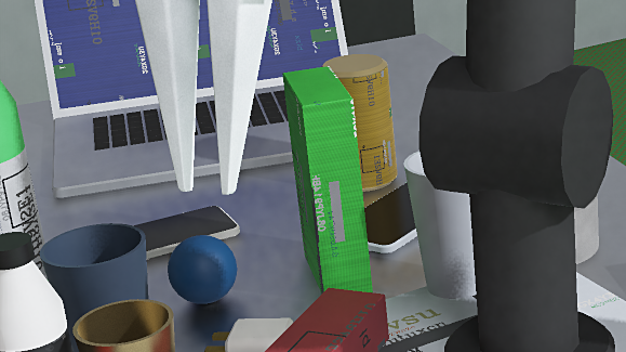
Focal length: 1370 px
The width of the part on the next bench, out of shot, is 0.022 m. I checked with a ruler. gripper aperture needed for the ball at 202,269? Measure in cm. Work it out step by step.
Depth ≈ 111.3 cm
Opposite edges: (168, 269), (236, 269)
Apparent span = 236 - 168 = 68 px
True span = depth × apparent span / focal length = 111.3 × 68 / 1370 = 5.5 cm
